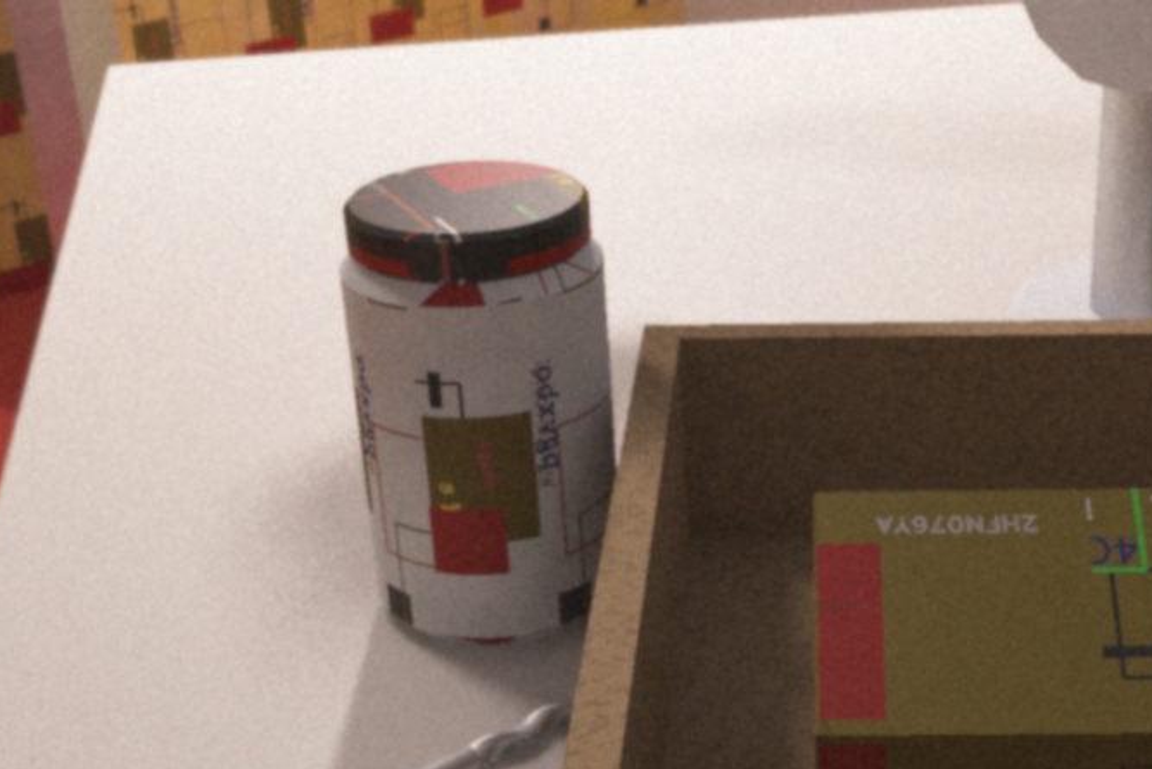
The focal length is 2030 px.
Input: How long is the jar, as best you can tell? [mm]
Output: 146
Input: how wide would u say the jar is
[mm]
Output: 75
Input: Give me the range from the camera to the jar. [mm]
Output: 579
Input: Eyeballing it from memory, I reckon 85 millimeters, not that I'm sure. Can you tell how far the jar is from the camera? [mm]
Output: 579
